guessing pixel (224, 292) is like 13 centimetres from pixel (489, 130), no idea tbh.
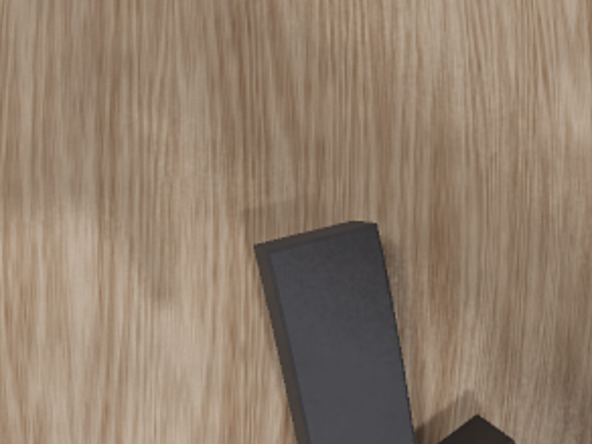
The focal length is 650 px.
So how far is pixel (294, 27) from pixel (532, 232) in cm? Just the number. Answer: 12.9
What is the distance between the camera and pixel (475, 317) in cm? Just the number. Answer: 26.3
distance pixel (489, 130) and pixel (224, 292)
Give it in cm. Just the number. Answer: 12.8
